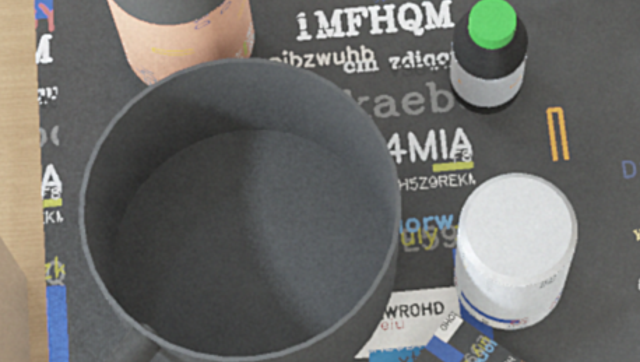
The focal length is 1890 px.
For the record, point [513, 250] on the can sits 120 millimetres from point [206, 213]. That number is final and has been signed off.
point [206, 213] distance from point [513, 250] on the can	120 millimetres
